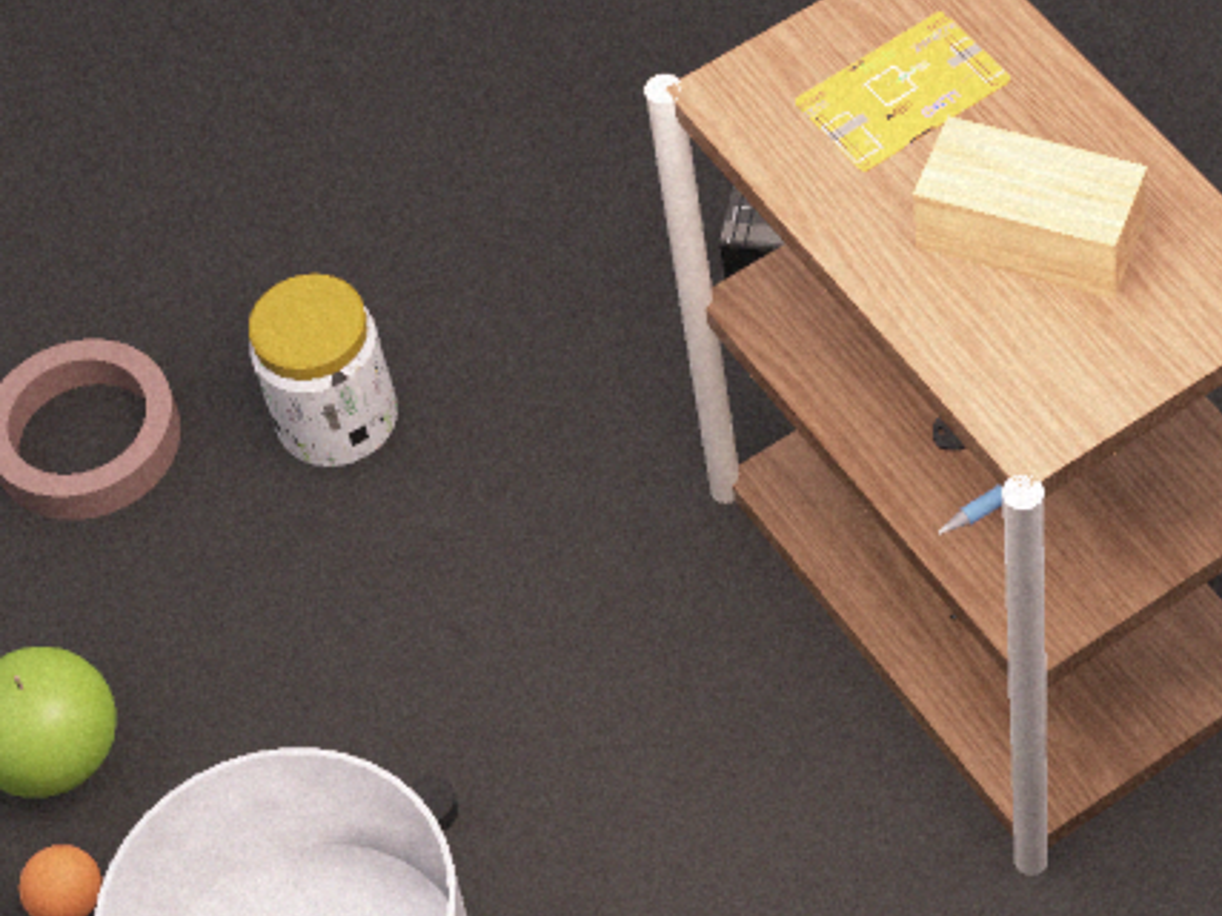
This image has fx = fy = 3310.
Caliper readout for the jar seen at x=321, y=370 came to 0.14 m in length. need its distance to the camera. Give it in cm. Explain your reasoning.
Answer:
Real size ≈ 14.0 cm (as stated)
Opposite edges: (291, 277), (352, 459)
Size in the image = √((352 − 291)² + (459 − 277)²) = 192 px
Distance from the camera = focal length × real size / size in the image = 3310 × 14.0 / 192 = 241.4 cm
